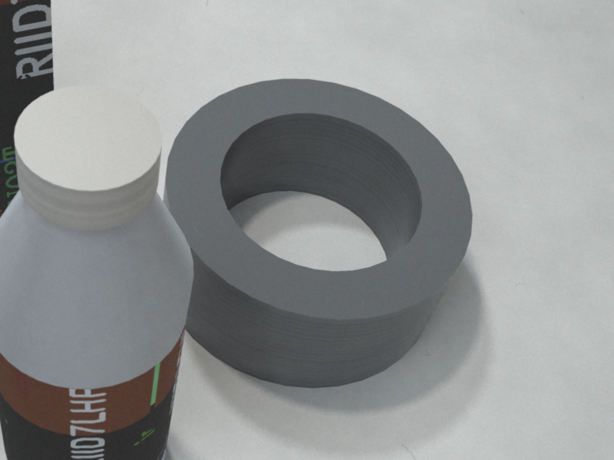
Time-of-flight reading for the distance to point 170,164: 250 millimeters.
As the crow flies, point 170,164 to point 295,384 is 70 millimeters.
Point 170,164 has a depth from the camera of 250 millimeters.
